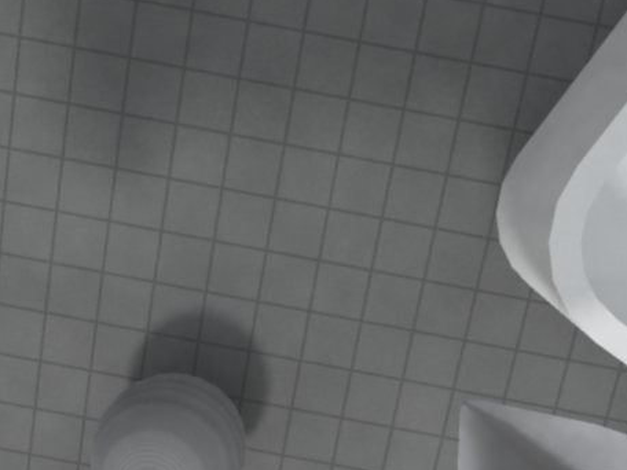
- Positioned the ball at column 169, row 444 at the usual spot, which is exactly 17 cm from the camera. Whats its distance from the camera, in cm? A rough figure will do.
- 17 cm
